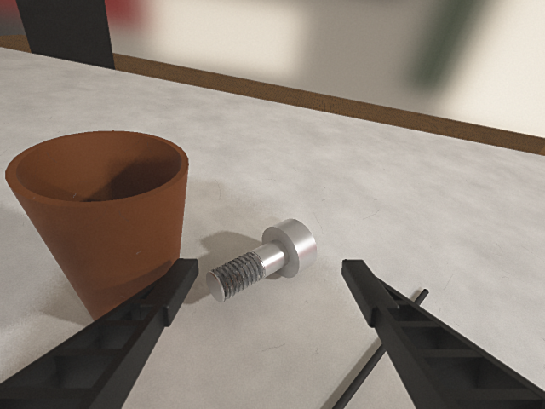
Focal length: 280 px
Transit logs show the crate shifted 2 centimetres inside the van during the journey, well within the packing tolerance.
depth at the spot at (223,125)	43 centimetres
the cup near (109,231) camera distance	10 centimetres
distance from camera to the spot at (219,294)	16 centimetres
